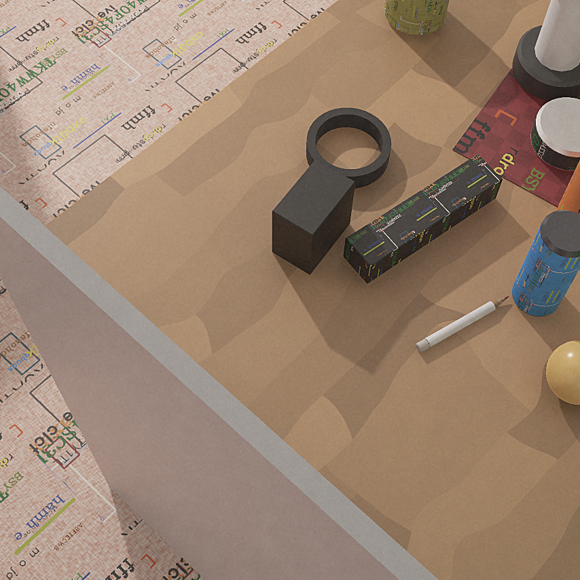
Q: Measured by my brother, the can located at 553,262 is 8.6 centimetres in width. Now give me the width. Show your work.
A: Actual size = 8.6 cm, as given
Answer: 8.6 cm
